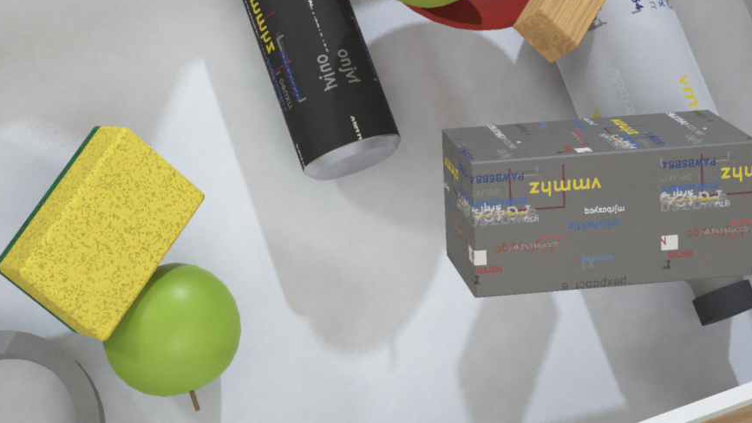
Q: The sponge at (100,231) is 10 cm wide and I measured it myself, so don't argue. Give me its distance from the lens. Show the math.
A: True span ≈ 10.0 cm (from the question)
Edges: (45, 308), (157, 154)
Span in pixels = √((157 - 45)² + (308 - 154)²) = 190 px
Focal length ≈ 1870 px
Distance from the camera = focal length · true span / span in pixels = 1870 · 10.0 / 190 = 98.4 cm
